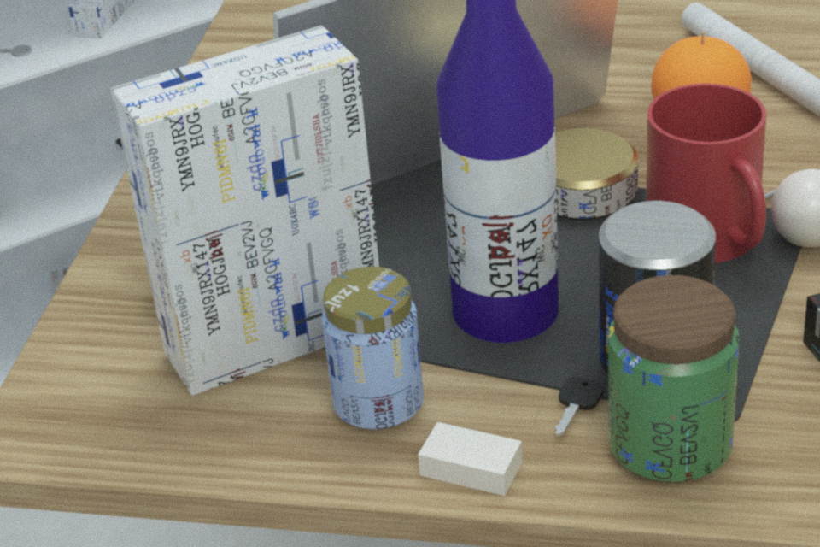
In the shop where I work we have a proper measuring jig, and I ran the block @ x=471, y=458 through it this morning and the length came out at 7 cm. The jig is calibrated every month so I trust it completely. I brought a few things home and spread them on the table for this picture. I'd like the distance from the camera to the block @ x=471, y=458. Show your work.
Real span ≈ 7.0 cm (given)
Opposite edges: (423, 446), (517, 469)
Span in pixels = √((517 − 423)² + (469 − 446)²) = 97 px
Focal length ≈ 1660 px
Depth = focal length × real span ÷ span in pixels = 1660 × 7.0 ÷ 97 = 119.8 cm
